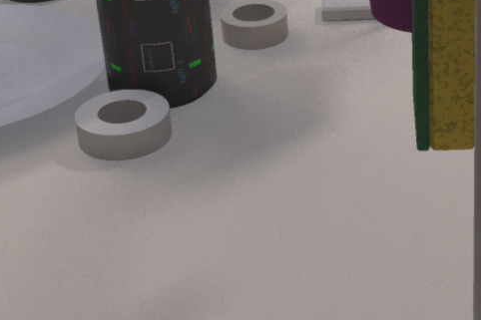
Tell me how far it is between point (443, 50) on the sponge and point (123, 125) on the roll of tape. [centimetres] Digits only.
31.6

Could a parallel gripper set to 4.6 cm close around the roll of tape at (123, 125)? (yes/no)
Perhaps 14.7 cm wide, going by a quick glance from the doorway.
no

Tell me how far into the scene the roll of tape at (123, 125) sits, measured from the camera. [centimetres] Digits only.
82.3

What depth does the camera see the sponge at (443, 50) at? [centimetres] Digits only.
57.5

